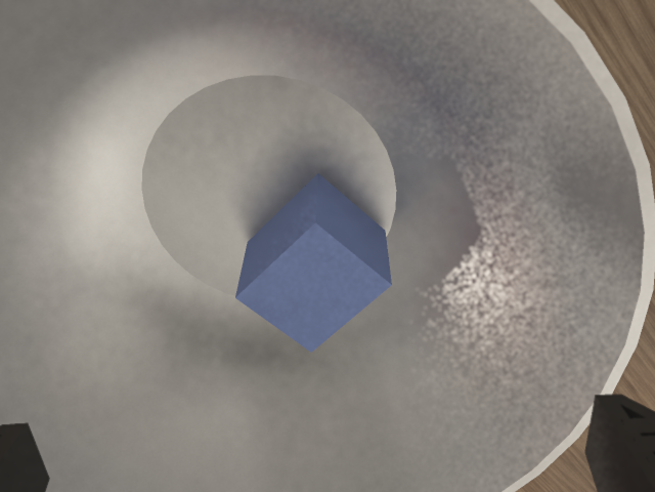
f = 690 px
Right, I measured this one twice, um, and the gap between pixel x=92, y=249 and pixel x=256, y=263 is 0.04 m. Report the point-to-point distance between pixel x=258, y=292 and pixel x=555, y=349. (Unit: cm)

Approximately 6.2 centimetres.

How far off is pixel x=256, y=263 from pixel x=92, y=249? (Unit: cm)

4 centimetres.

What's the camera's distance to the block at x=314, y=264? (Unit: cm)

Approximately 13.9 centimetres.

